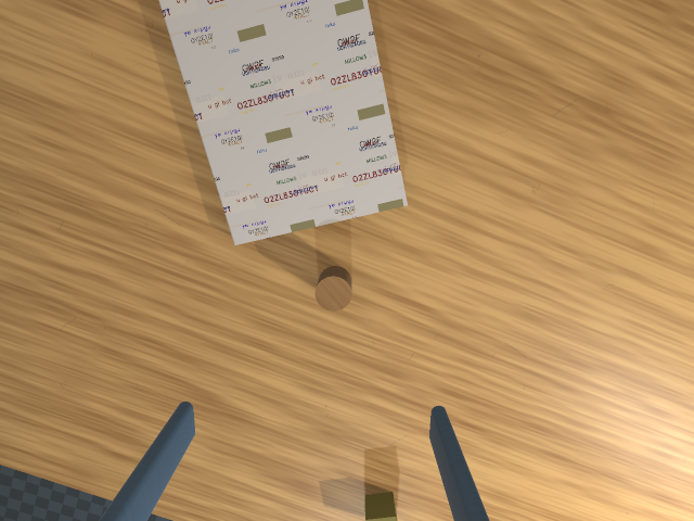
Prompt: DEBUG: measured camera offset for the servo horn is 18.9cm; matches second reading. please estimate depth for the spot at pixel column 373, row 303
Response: Roughly 33.2cm.

